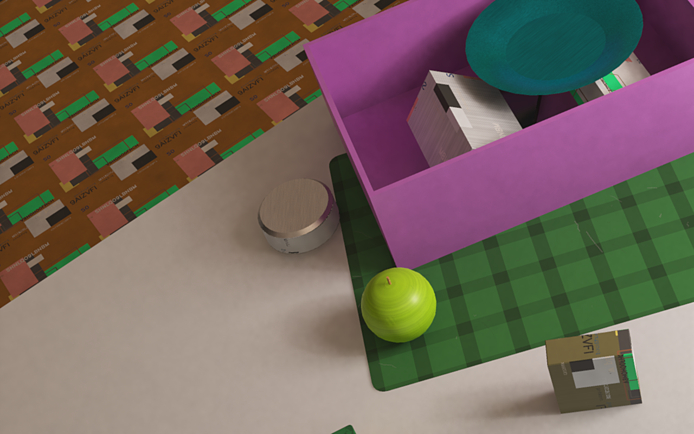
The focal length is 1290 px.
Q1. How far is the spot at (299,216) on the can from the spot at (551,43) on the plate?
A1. ~32.5 cm

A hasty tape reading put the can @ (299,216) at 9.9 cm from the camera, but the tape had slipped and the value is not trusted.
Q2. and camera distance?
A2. ~137.4 cm

